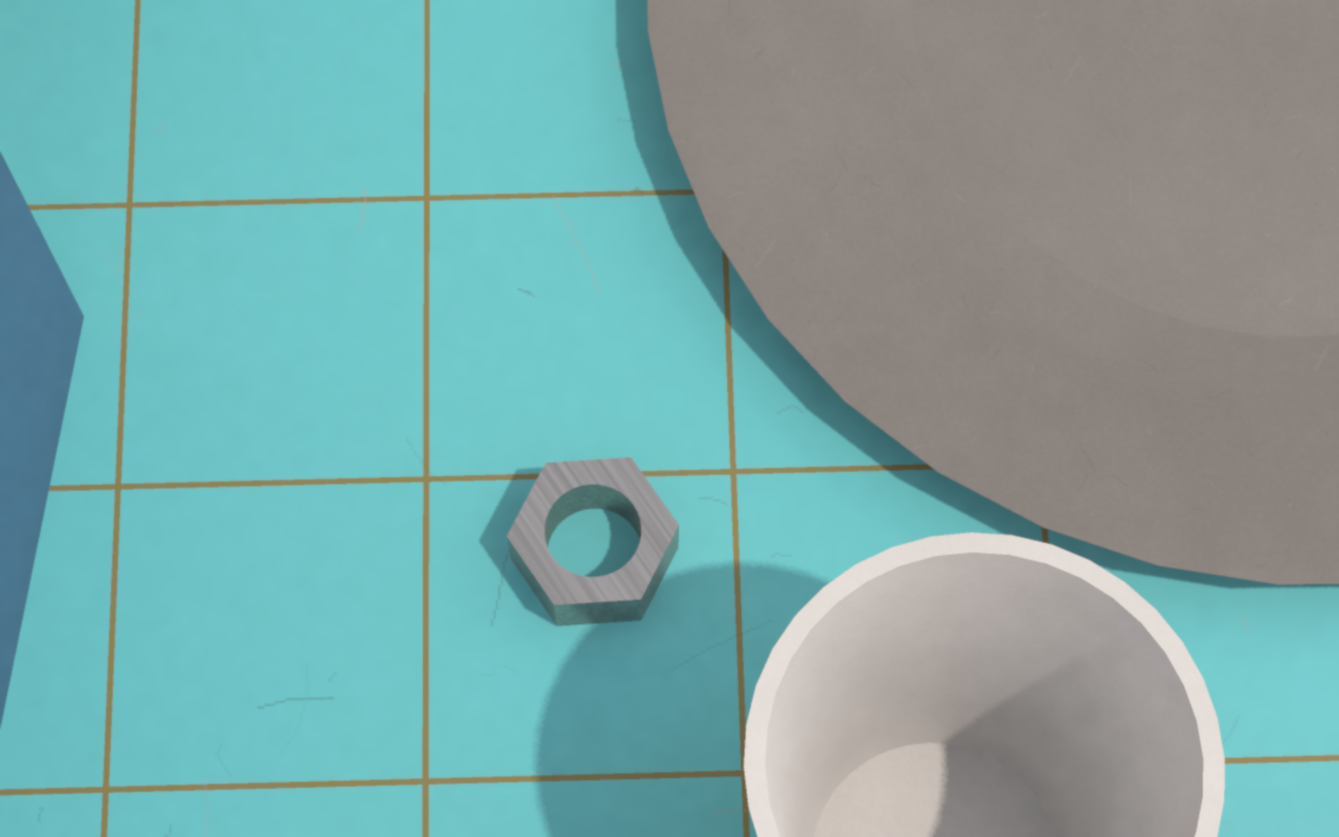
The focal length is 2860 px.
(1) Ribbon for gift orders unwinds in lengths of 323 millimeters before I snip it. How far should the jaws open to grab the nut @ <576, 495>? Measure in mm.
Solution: 29 millimeters
